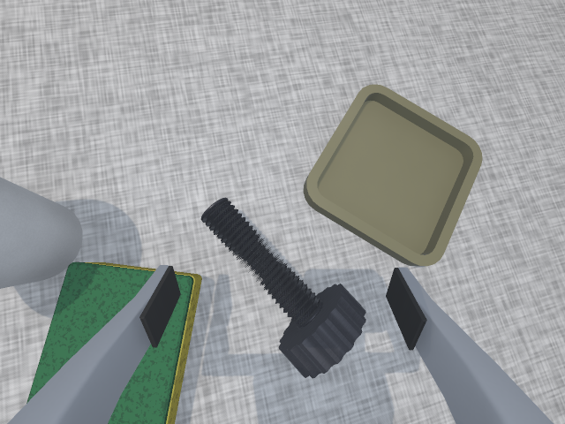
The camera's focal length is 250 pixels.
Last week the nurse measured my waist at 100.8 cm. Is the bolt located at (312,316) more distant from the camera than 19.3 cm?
No

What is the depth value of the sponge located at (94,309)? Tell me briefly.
The depth of the sponge located at (94,309) is 12.4 cm.

